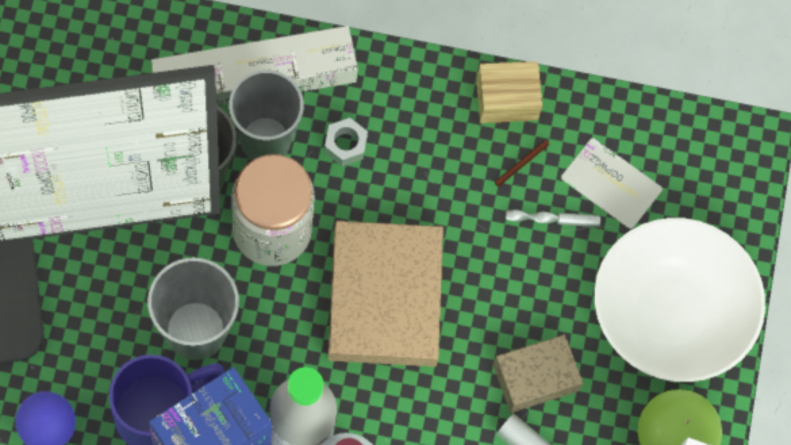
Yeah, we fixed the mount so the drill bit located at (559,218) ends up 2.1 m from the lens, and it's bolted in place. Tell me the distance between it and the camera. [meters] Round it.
2.1 m.
